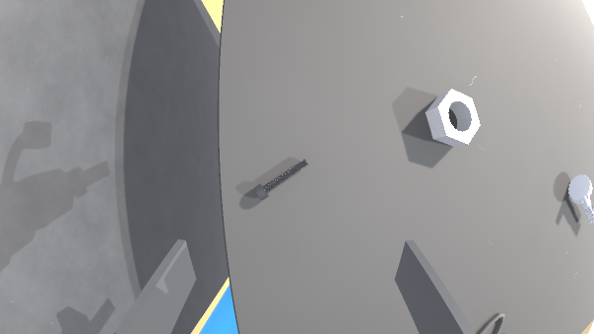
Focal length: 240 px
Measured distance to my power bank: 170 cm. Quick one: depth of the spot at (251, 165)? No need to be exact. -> 17 cm
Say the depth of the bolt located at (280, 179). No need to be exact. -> 16 cm
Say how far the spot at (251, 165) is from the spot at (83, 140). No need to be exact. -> 31 cm
